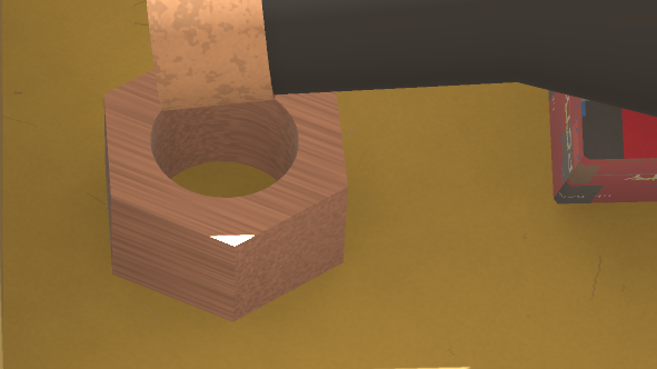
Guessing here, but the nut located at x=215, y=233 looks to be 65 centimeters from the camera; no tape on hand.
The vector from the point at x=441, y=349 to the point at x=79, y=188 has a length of 7 centimeters.
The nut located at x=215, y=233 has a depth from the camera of 59 centimeters.
